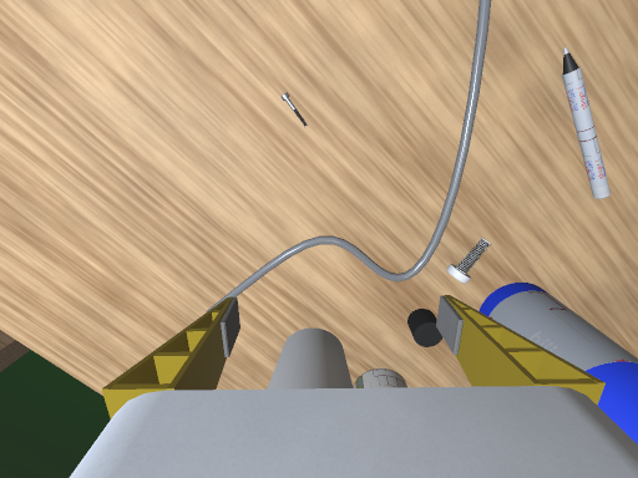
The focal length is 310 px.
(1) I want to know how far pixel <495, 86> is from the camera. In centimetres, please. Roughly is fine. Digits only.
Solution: 22
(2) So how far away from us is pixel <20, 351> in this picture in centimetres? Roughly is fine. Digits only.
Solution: 120
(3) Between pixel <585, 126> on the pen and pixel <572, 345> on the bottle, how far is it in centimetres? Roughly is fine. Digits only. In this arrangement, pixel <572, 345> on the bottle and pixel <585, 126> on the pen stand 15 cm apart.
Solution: 15
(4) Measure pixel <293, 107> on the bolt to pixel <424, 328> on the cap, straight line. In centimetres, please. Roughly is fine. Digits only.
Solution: 20
